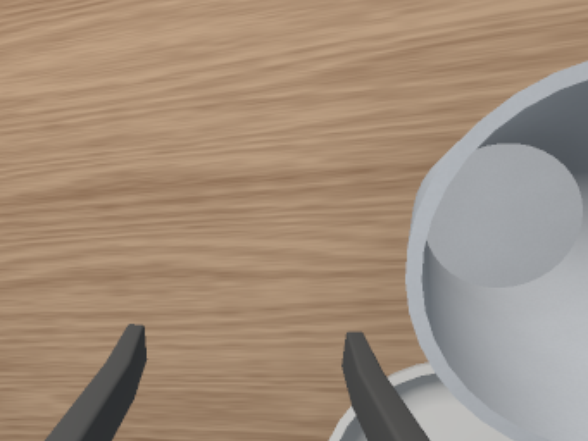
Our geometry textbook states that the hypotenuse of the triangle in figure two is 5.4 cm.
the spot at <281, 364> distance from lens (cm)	17.9
